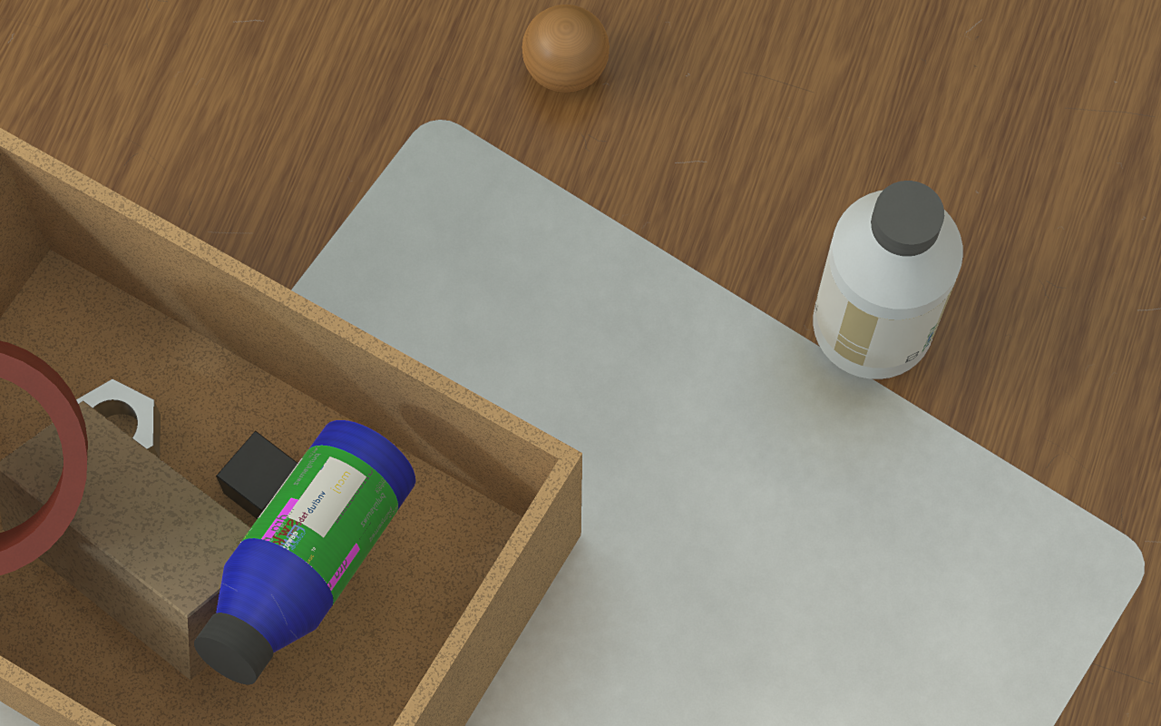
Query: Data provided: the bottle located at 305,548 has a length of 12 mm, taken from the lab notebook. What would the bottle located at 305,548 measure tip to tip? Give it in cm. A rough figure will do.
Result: That 12 mm doesn't fit this picture. I'd estimate 12 centimetres.
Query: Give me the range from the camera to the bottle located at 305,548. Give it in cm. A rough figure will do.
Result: roughly 97 centimetres
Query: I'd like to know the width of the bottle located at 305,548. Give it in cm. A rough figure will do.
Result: roughly 5 centimetres
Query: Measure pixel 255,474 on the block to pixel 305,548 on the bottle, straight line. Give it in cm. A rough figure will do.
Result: roughly 11 centimetres
